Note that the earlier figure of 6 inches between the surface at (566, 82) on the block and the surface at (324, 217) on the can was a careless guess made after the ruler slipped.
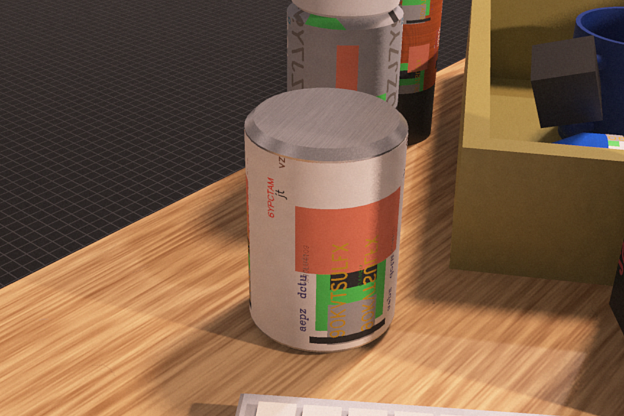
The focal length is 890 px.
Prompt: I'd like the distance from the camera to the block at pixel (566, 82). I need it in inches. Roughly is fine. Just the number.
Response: 20

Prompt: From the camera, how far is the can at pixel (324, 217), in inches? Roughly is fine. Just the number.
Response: 15

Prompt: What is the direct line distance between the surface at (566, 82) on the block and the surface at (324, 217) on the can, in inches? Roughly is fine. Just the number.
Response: 8

